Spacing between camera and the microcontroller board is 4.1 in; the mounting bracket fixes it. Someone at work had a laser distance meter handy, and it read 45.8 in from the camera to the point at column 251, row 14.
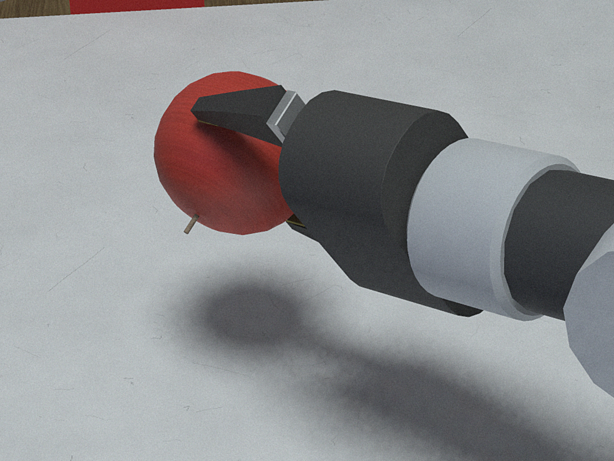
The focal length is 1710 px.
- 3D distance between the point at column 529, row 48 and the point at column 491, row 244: 19.5 in
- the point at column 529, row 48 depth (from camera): 43.9 in
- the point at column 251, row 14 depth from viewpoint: 45.8 in
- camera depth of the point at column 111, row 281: 35.7 in
